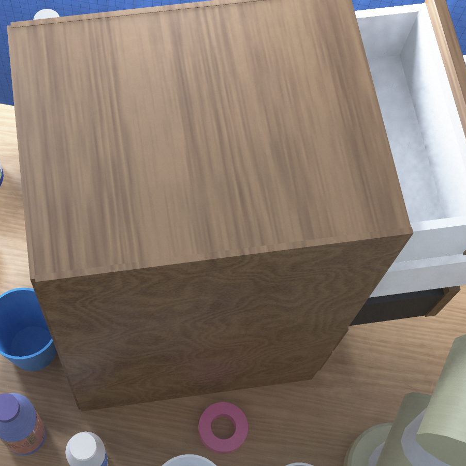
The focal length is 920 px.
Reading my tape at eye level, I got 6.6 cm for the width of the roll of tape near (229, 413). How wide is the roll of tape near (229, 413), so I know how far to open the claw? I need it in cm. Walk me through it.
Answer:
True span = 6.6 cm, as given
So the width is 6.6 cm.
